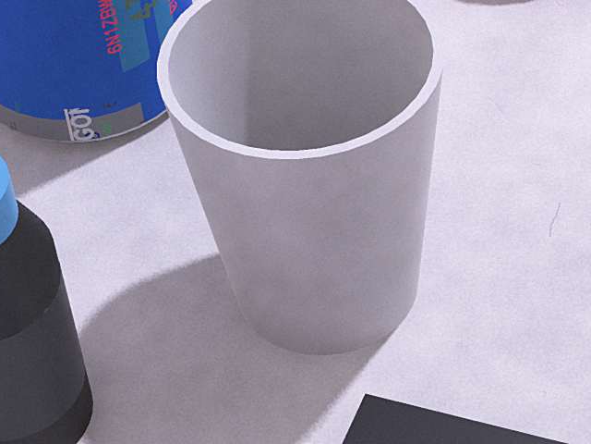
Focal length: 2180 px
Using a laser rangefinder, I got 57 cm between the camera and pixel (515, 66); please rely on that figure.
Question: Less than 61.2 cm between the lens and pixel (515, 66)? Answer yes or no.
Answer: Yes

